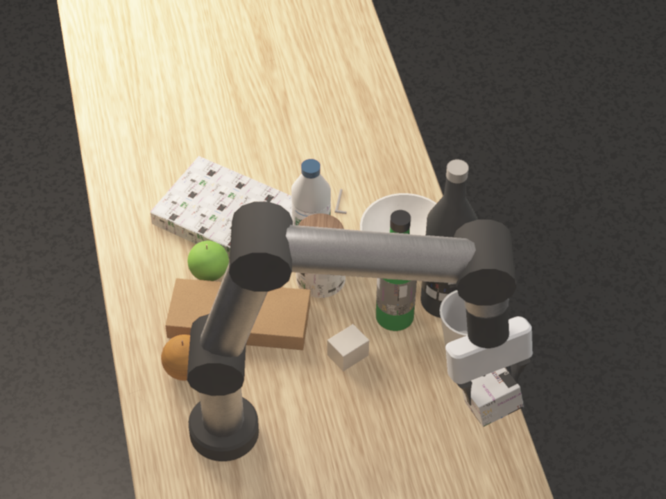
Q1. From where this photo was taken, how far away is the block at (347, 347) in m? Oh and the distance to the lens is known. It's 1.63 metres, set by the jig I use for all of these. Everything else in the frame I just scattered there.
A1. 1.63

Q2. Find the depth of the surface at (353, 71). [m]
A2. 1.96

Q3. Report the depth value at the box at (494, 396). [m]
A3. 1.51

